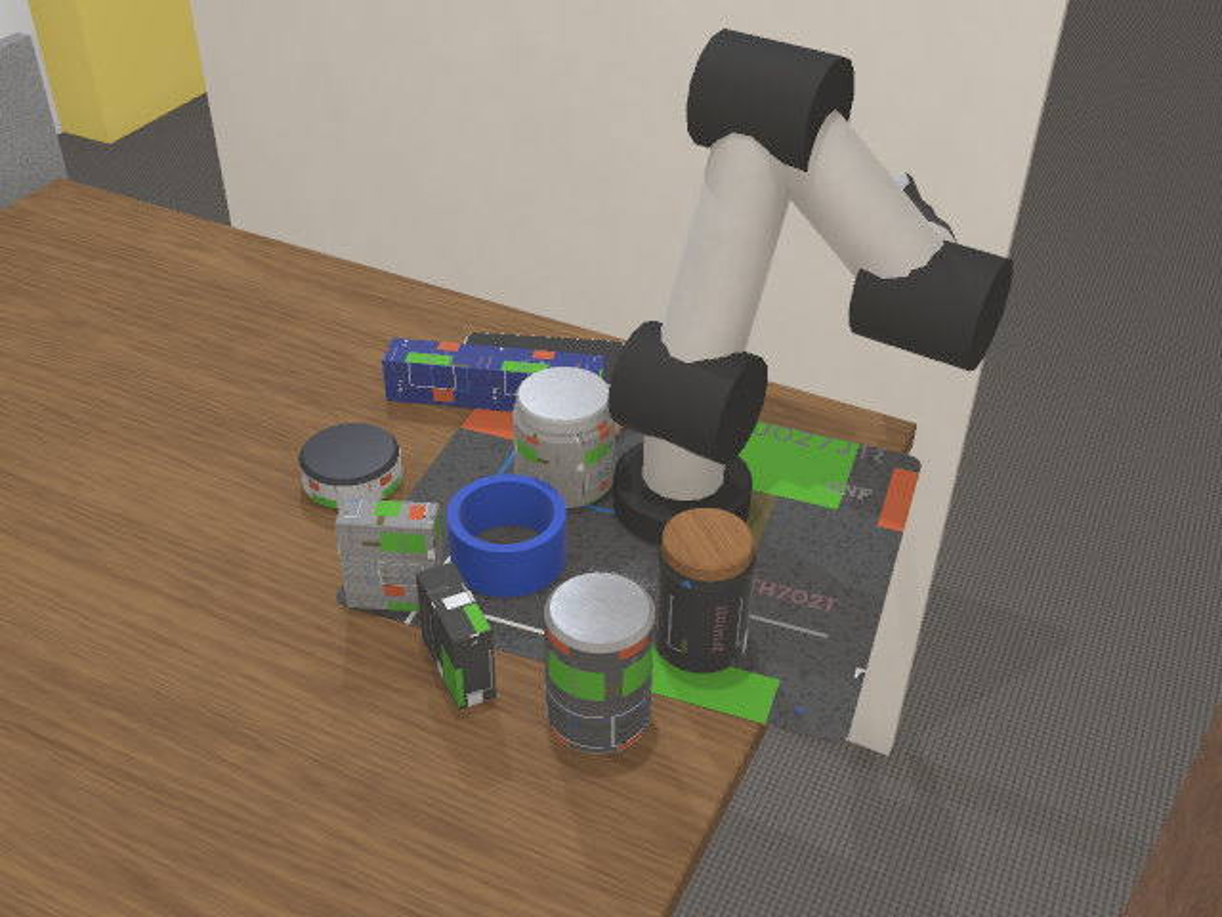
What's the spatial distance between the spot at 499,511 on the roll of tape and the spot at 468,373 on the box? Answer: Estimated: 17 cm.
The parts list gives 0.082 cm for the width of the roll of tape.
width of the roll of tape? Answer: 0.082 cm can't be right. It looks like about 9 cm.
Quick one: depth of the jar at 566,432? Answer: 105.6 cm or so.
